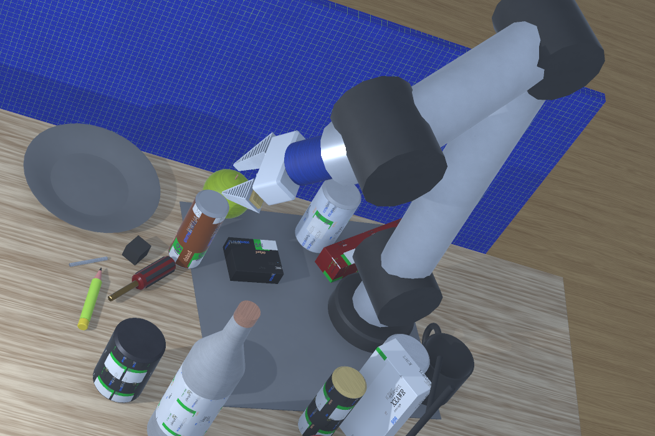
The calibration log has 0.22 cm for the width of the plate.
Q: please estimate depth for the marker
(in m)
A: Roughly 2.11 m.
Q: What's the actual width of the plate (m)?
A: About 0.22 m, going by the photo. Is 0.22 cm a typo?
